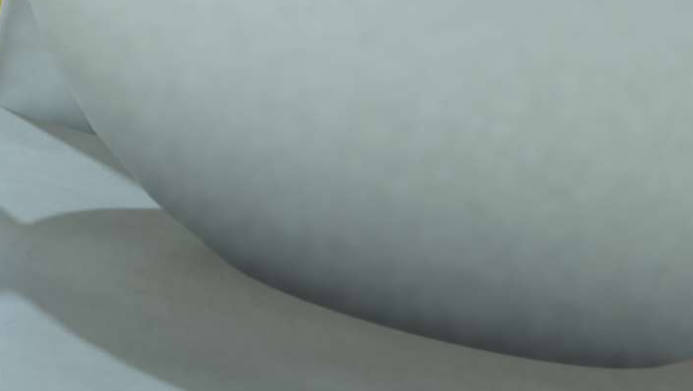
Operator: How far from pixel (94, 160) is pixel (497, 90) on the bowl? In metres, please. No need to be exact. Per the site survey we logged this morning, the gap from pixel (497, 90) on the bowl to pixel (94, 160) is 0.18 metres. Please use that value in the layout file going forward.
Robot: 0.18
